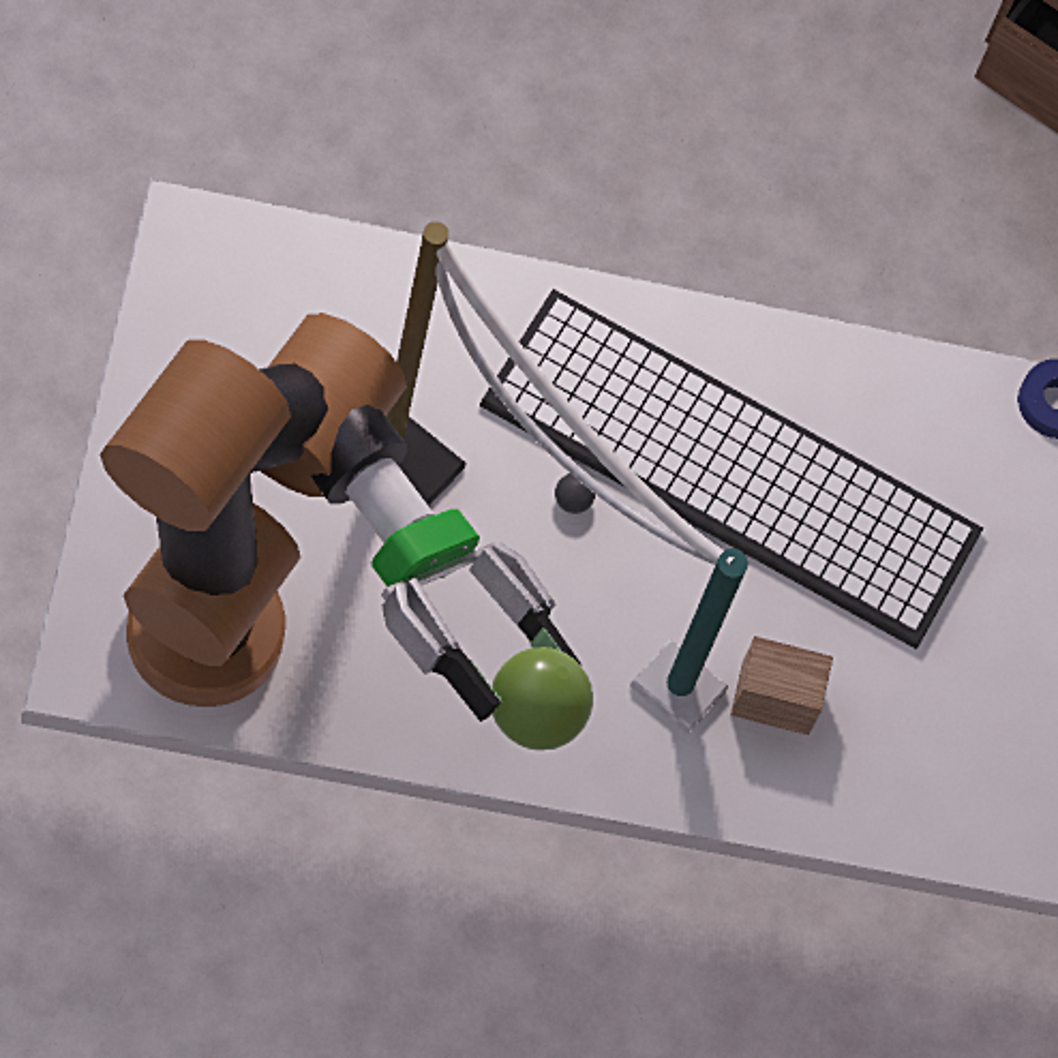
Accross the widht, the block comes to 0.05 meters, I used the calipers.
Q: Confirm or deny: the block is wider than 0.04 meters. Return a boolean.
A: True
